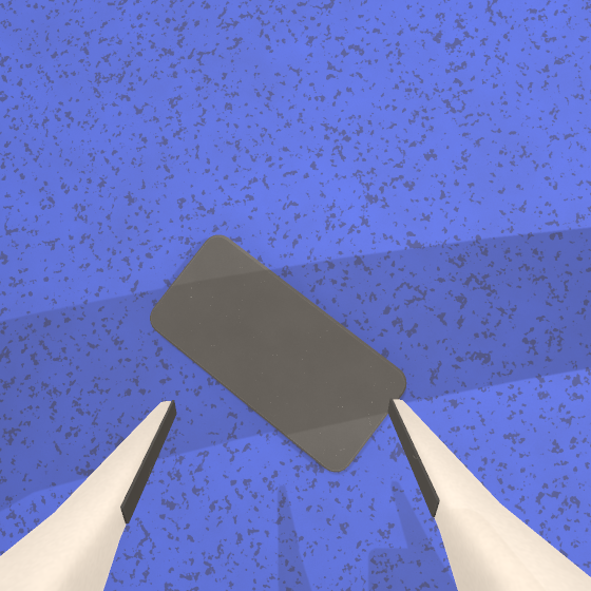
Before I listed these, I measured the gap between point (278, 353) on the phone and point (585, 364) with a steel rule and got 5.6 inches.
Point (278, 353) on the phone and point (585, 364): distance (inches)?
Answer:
5.6 inches
